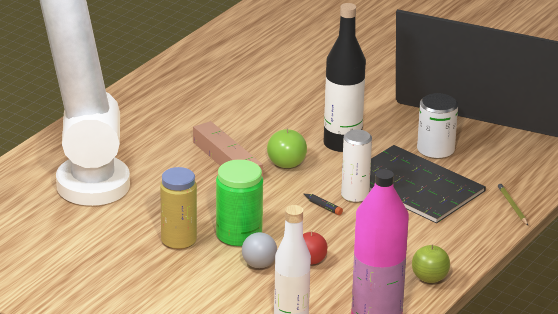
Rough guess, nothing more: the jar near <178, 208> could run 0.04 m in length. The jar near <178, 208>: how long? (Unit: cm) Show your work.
Depth: about 370.4 cm
Opposite edges: (178, 167), (178, 248)
Size in pixels = 248 - 167 = 81 px
Focal length: about 2050 px
Real size = depth * size in pixels / focal length = 370.4 * 81 / 2050 = 14.6 cm
